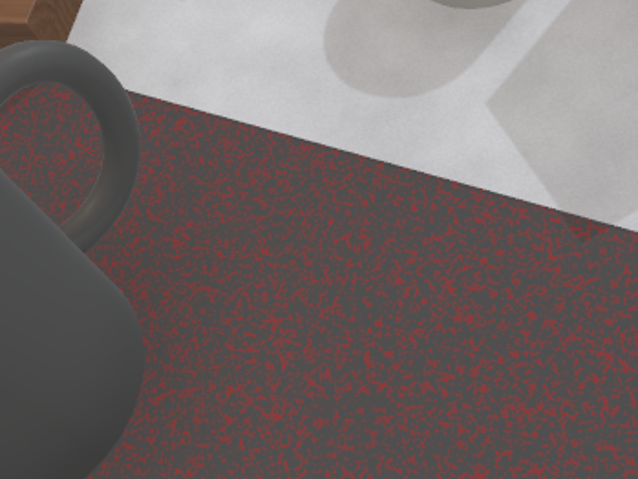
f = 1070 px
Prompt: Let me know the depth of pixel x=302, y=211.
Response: 30.5 cm

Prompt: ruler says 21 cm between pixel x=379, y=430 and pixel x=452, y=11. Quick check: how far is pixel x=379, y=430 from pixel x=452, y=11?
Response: 21 cm

